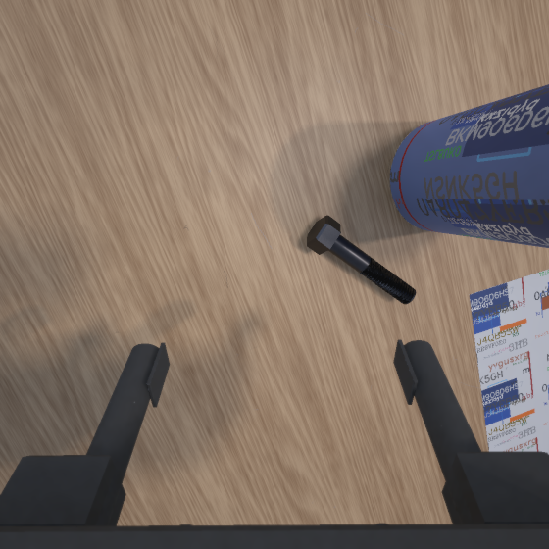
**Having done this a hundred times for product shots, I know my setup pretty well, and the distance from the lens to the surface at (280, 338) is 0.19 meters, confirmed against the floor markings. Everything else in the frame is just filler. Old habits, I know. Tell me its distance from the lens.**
It's 0.19 meters away.

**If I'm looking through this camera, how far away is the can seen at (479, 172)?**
0.126 meters from the camera.

